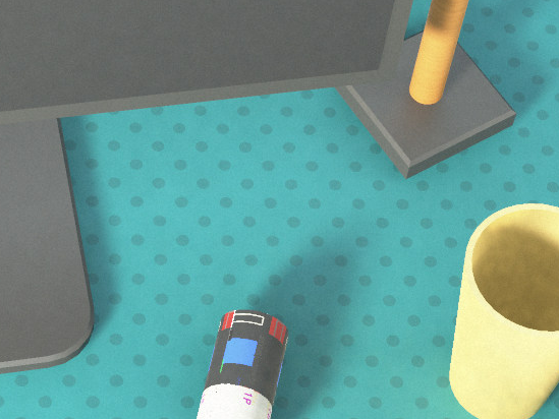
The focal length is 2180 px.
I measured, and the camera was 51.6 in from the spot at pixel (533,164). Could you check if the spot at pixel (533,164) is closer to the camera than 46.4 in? No
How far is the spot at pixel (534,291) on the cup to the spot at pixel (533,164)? About 5.2 in
